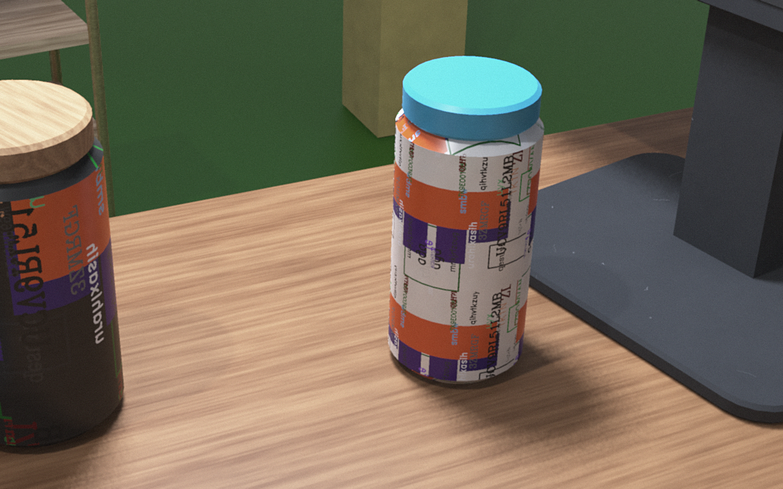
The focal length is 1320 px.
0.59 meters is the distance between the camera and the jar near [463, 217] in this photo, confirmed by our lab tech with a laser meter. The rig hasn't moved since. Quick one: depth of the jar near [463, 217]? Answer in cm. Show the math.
Distance ≈ 59.0 cm, as given
No estimate is needed, so the answer is 59.0 cm.
